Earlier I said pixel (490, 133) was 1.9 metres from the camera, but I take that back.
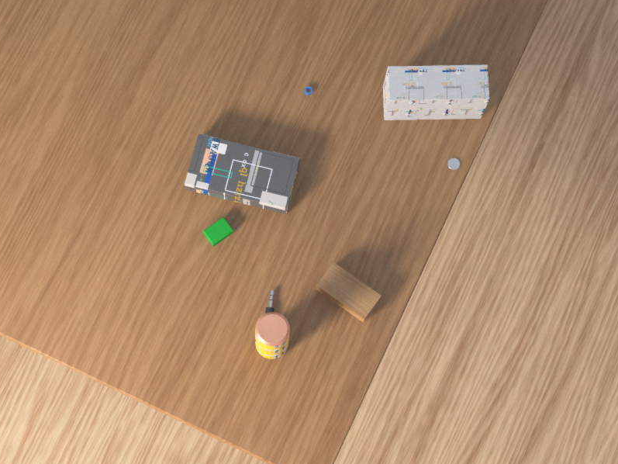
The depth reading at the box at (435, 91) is 2.4 metres.
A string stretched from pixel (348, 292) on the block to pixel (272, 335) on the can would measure 0.2 metres.
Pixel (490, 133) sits 3.4 metres from the camera.
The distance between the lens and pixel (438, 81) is 2.5 metres.
